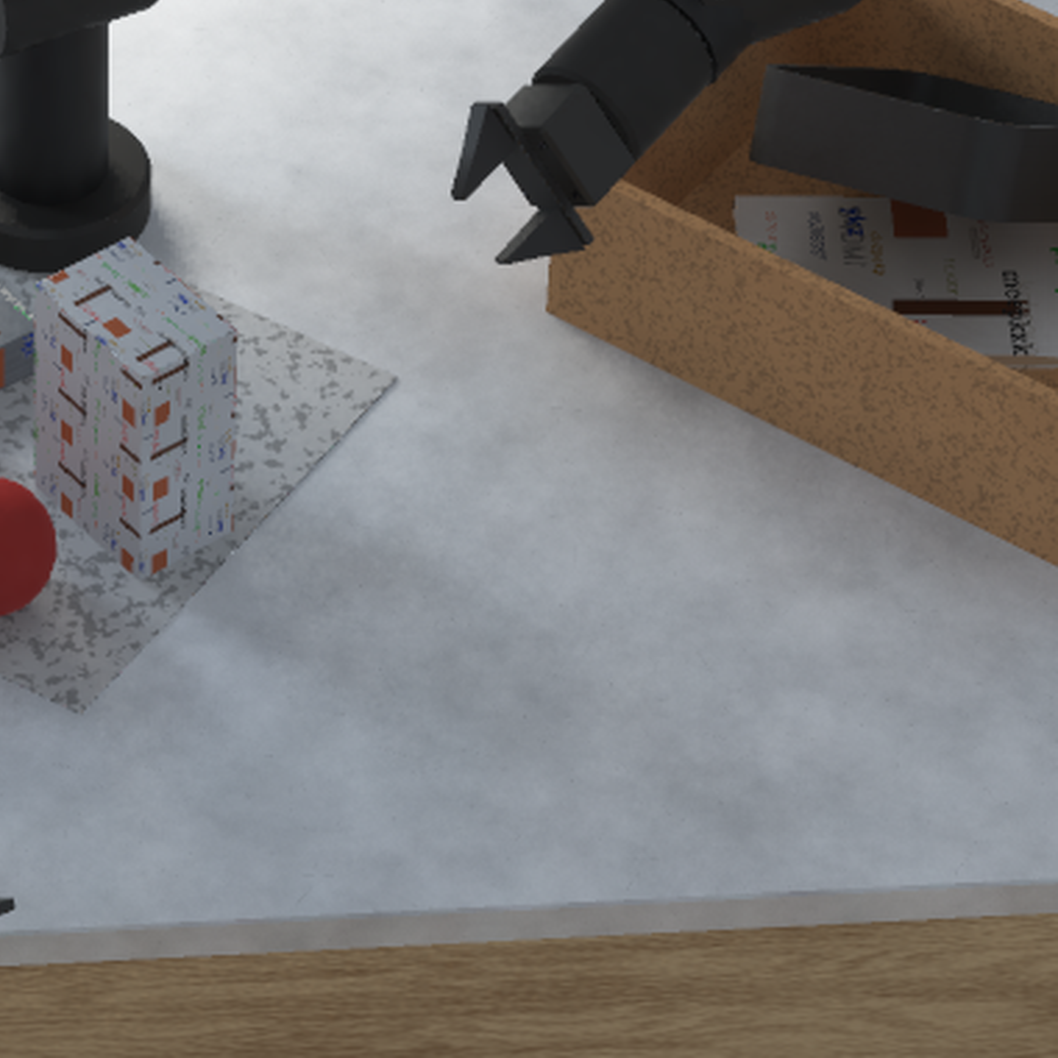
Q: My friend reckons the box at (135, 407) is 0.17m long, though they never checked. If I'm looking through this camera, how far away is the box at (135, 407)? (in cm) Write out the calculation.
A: Physical size ≈ 19.3 cm
Edge pixels: (135, 243), (135, 574)
Size in pixels = 574 − 243 = 331 px
Focal length ≈ 6360 px
Depth = focal length × physical size ÷ size in pixels = 6360 × 19.3 ÷ 331 = 370.8 cm
